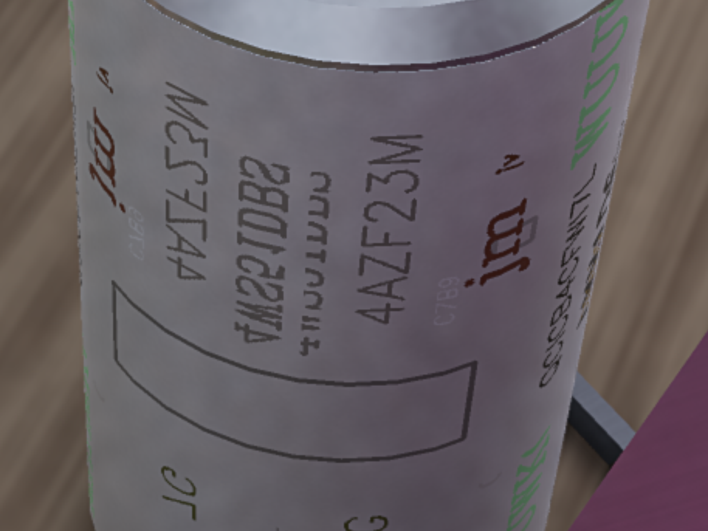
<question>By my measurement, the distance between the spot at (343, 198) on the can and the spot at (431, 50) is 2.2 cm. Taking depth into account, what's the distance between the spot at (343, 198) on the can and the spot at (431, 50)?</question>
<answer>2.2 cm.</answer>
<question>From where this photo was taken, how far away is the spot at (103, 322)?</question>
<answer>30.4 cm.</answer>
